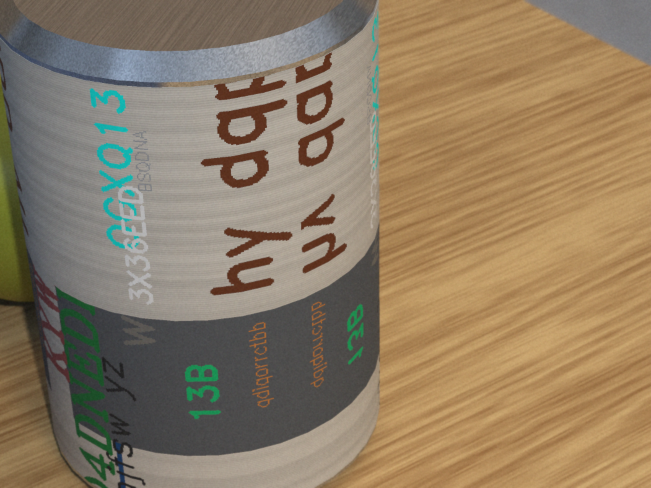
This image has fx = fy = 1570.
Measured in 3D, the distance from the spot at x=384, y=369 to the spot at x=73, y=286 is 9.6cm.
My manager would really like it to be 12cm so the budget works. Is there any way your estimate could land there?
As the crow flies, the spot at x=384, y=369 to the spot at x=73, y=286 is 9.6cm.
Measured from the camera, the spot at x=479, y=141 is 46.6cm away.
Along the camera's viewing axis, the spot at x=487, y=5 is 54.5cm out.
